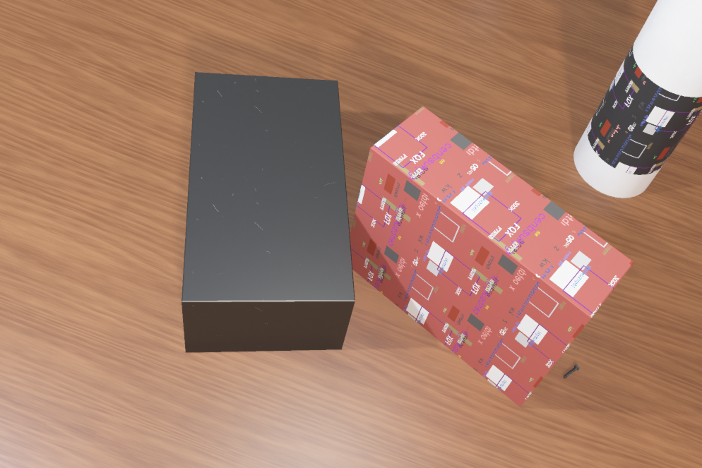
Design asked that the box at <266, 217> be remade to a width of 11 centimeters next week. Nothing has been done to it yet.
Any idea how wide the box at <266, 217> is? 13 centimeters.
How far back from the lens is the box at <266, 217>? 63 centimeters.
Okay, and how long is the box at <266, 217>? 24 centimeters.
